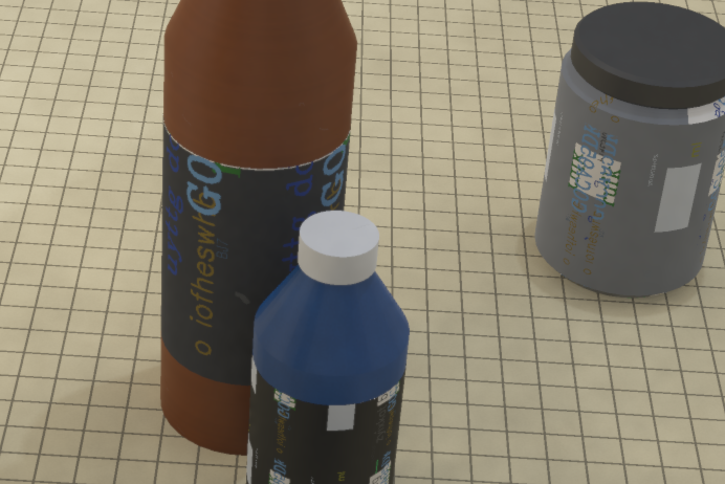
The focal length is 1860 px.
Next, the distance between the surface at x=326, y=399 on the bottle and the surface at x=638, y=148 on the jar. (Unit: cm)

23.8 centimetres

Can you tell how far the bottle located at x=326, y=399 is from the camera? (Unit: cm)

70.6 centimetres

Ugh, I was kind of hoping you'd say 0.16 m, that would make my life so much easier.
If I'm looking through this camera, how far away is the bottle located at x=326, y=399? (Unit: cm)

70.6 centimetres

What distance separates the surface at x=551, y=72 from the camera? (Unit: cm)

110 centimetres

